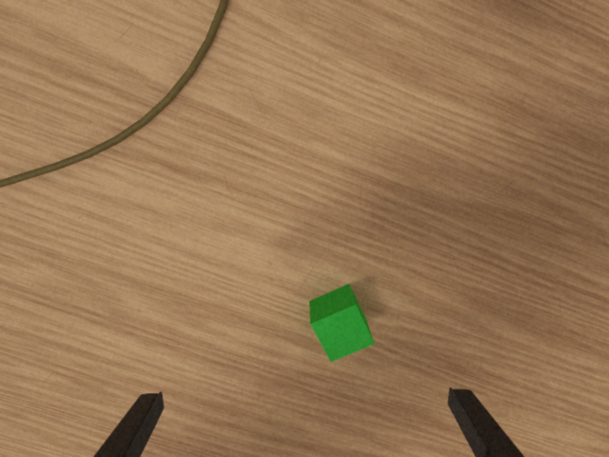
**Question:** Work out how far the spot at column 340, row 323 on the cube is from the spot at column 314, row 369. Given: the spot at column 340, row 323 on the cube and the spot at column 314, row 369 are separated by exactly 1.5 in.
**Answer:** 1.5 in

